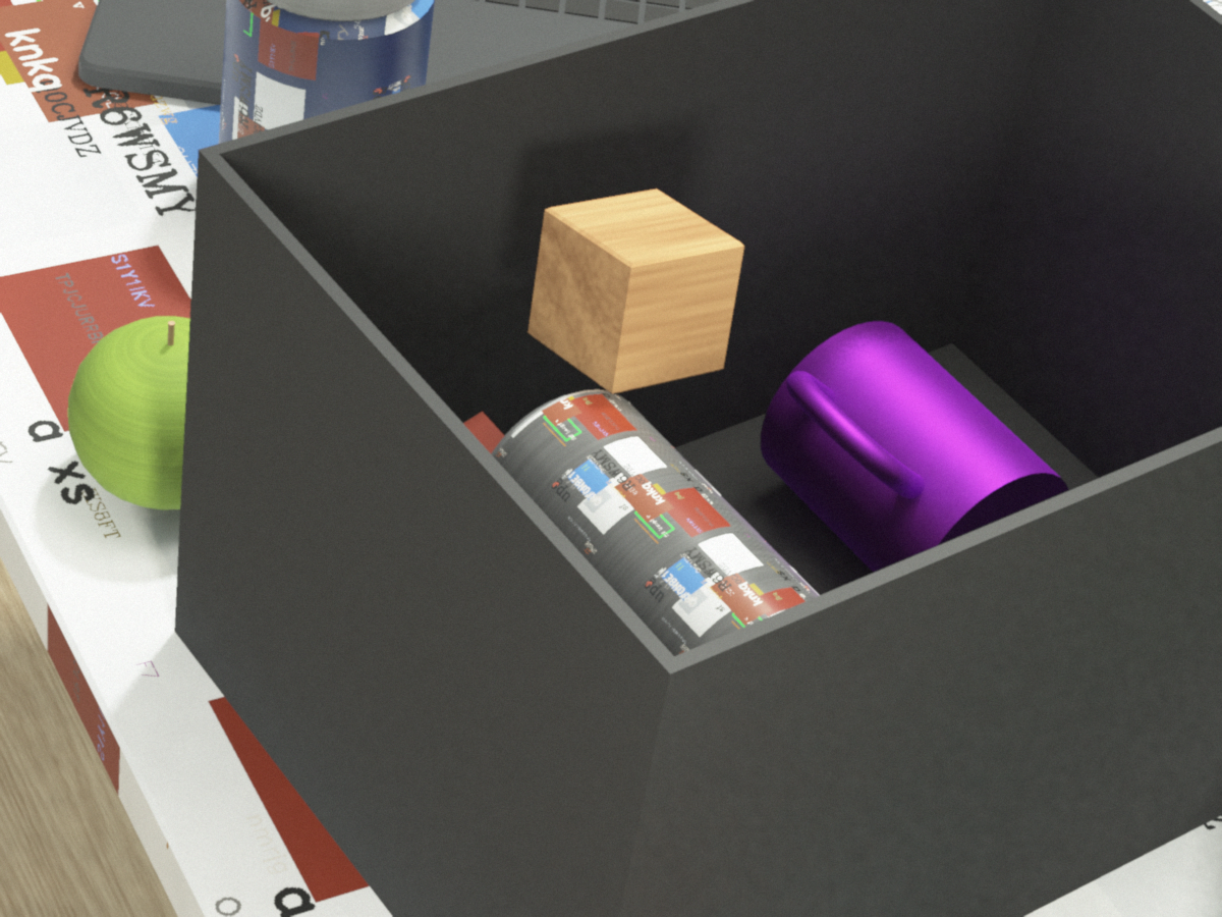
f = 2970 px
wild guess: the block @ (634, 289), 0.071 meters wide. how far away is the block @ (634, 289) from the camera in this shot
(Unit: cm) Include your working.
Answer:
Actual size ≈ 6.6 cm
Edges: (536, 278), (733, 305)
Size in pixels = sqrt((733 - 536)^2 + (305 - 278)^2) = 199 px
Distance from the camera = focal length * actual size / size in pixels = 2970 * 6.6 / 199 = 98.5 cm
